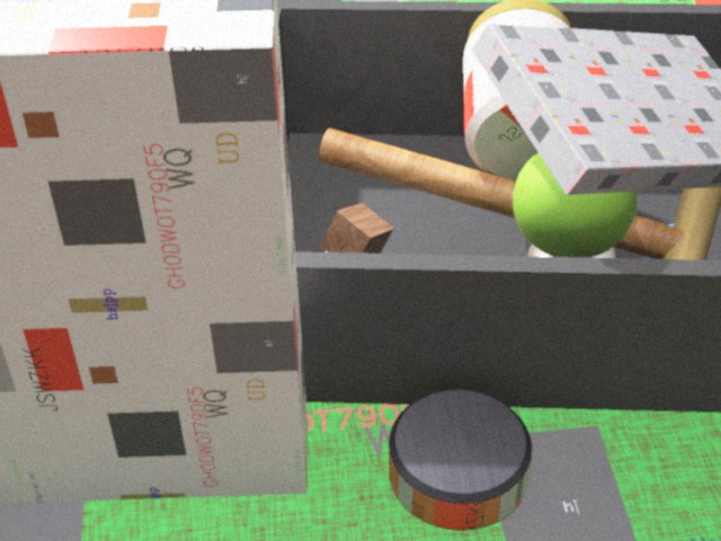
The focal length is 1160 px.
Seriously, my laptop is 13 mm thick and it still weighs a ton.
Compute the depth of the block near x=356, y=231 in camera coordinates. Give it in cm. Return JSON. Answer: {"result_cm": 74}
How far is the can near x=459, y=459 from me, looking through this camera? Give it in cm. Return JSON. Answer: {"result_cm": 67.7}
